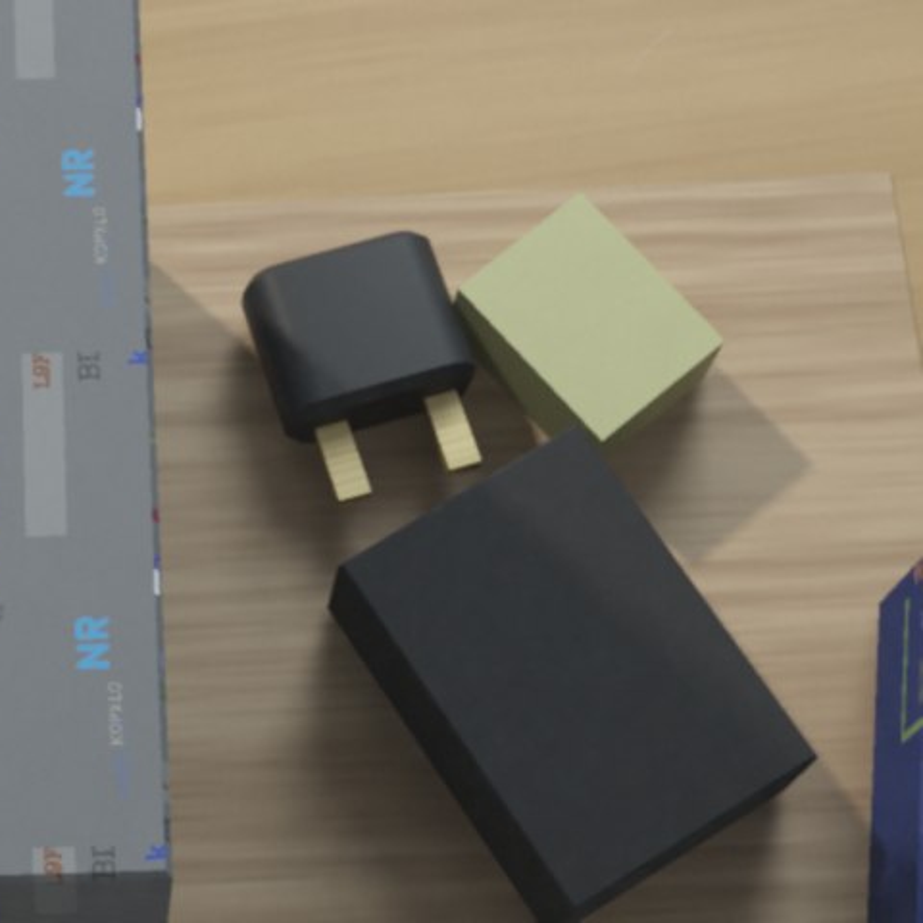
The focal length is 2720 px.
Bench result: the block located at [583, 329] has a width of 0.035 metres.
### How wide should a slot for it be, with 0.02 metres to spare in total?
0.055 metres.

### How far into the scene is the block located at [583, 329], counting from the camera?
0.426 metres.

